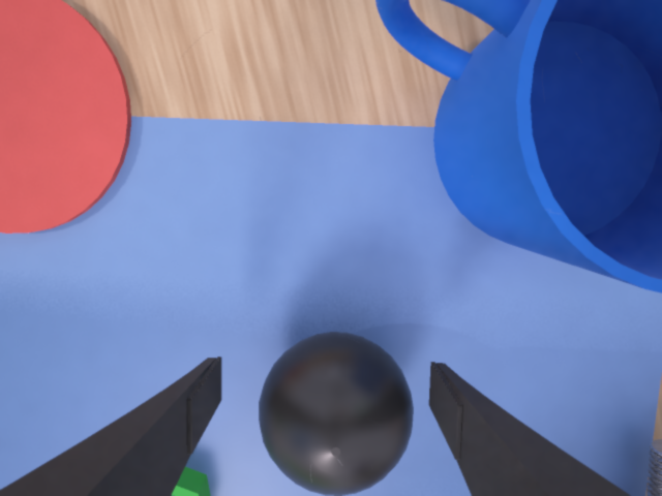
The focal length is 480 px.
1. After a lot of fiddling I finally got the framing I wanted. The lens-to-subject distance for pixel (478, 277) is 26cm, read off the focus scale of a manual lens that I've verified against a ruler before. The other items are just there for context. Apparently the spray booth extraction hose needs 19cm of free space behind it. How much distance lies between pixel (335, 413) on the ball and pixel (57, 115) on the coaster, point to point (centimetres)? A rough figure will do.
~20cm
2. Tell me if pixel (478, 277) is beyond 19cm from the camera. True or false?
True
